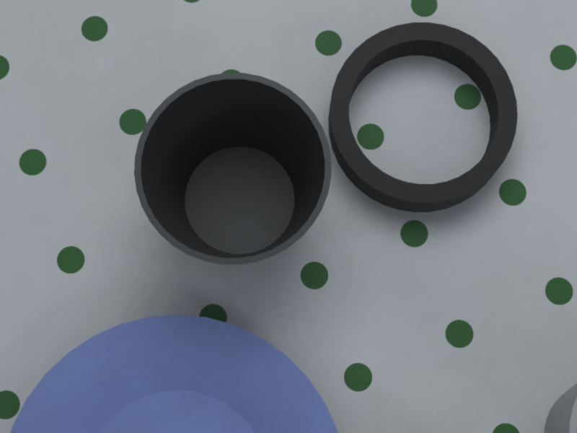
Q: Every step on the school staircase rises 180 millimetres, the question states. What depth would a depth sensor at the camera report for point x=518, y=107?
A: 593 millimetres.
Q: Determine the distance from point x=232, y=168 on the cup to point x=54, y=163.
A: 94 millimetres.
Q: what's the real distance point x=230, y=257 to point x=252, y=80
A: 83 millimetres.
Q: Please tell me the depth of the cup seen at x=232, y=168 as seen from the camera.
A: 582 millimetres.
